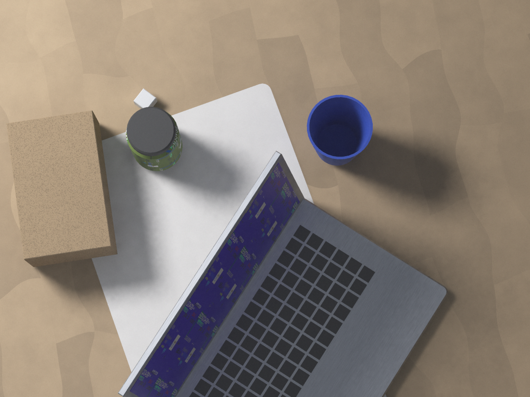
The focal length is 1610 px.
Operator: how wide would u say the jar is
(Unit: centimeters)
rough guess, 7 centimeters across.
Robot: Around 6 centimeters.
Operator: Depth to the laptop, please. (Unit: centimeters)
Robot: Around 200 centimeters.
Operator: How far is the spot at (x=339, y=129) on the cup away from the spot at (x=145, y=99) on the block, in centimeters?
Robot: Around 25 centimeters.
